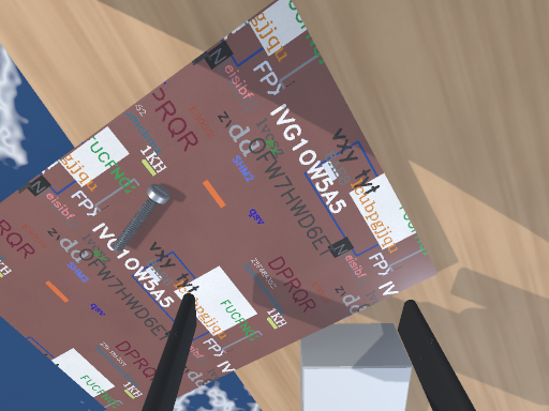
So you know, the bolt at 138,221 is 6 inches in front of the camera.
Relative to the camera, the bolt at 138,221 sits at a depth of 6 inches.
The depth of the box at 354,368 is 7.1 inches.
